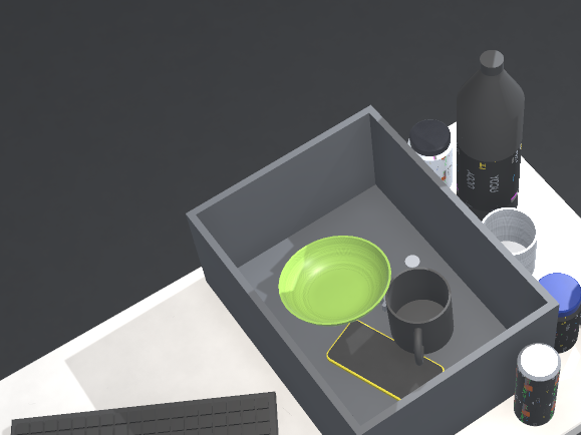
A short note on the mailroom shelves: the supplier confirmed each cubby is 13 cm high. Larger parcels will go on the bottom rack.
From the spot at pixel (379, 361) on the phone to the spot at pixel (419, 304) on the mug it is 10 cm.
